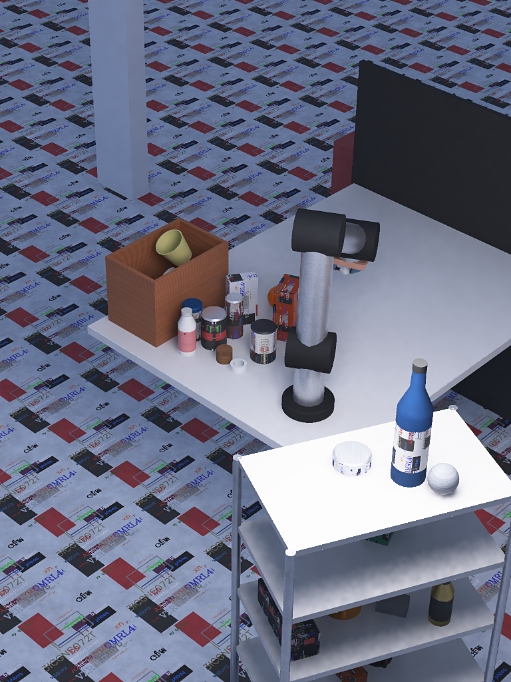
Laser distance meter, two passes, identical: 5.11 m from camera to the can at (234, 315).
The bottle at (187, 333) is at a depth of 5.03 m.
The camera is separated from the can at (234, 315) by 5.11 m.
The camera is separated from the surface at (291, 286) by 5.09 m.
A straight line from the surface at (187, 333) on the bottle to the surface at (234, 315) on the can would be 0.2 m long.
